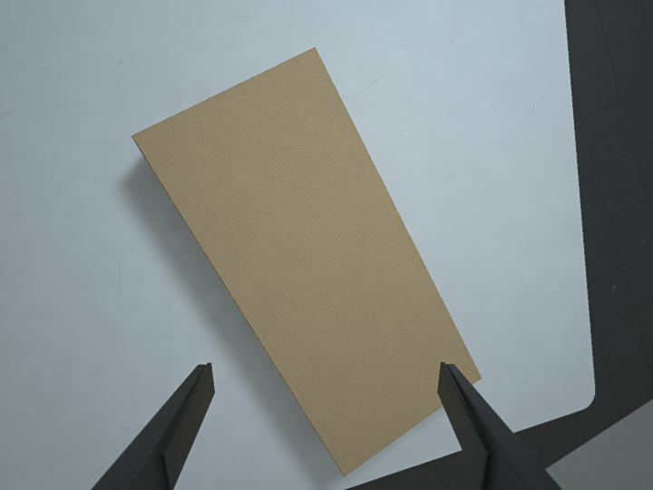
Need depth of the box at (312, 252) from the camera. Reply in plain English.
Seen from the camera, the box at (312, 252) lies at a depth of 0.228m.
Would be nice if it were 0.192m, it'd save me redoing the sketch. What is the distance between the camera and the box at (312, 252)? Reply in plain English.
In camera coordinates, the box at (312, 252) has a depth of 0.228m.
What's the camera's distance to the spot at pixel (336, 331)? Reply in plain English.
The spot at pixel (336, 331) is at a depth of 0.236m.
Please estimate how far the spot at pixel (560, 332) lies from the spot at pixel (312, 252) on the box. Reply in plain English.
Measured in 3D, the distance from the spot at pixel (312, 252) on the box to the spot at pixel (560, 332) is 0.254m.
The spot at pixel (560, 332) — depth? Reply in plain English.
The spot at pixel (560, 332) has a depth from the camera of 0.322m.
